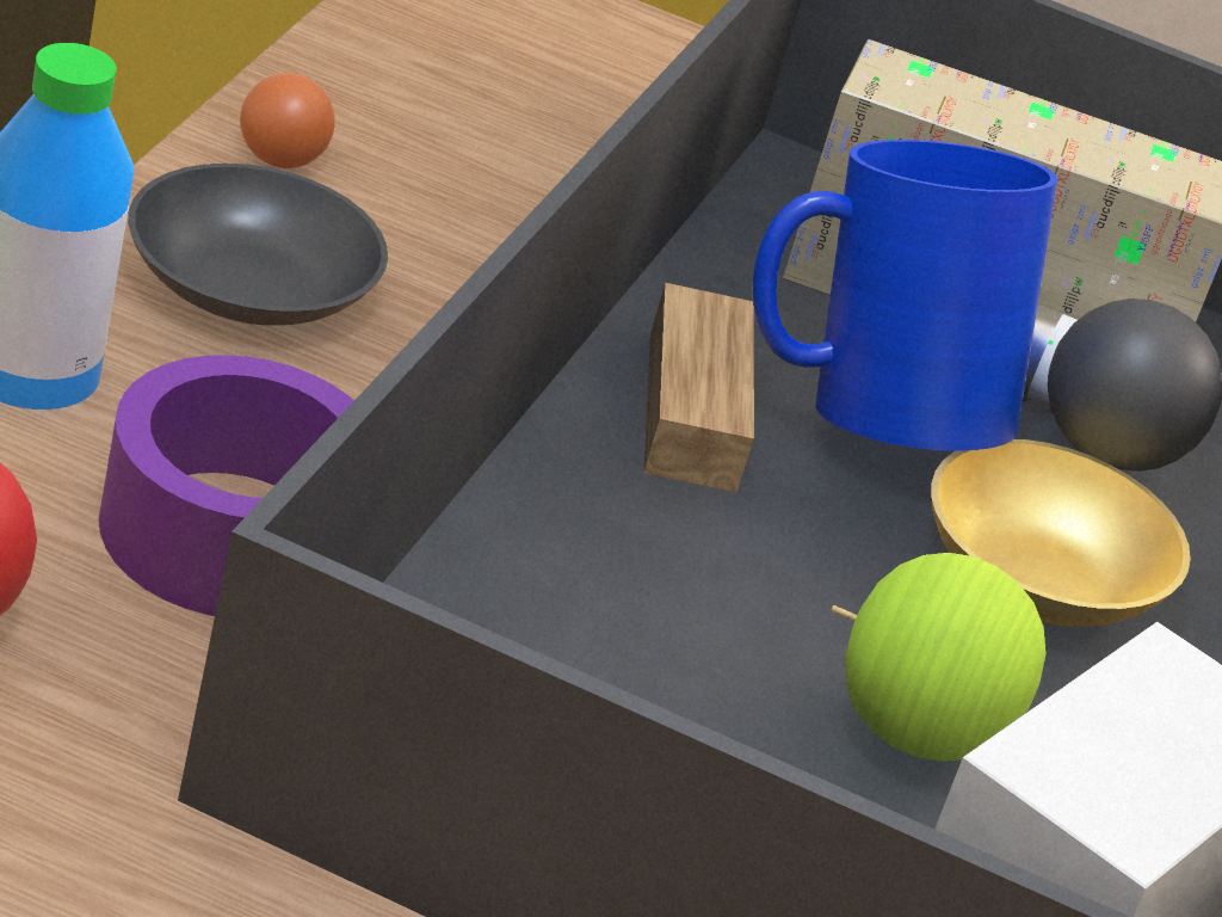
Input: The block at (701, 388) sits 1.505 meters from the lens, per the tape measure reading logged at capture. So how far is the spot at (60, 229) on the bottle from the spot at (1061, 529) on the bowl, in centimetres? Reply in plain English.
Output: 50.3 centimetres
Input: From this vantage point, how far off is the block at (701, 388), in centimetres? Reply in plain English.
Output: 150.5 centimetres, going by the figure you gave.
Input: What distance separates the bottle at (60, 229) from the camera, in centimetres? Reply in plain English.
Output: That's 137.5 centimetres.
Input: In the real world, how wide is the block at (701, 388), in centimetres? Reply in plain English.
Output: 5.1 centimetres
